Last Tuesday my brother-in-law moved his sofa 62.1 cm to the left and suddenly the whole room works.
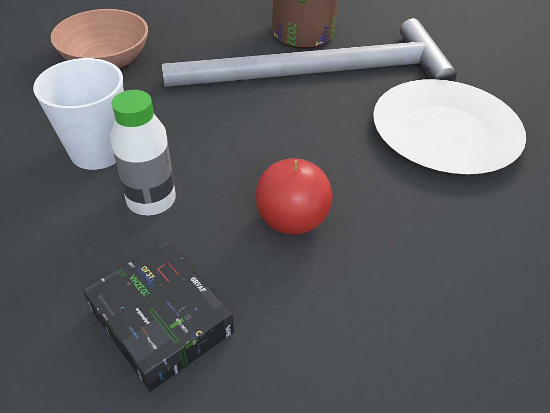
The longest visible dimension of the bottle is 11.1 cm.
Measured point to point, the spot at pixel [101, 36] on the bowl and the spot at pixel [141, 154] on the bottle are 30.2 cm apart.
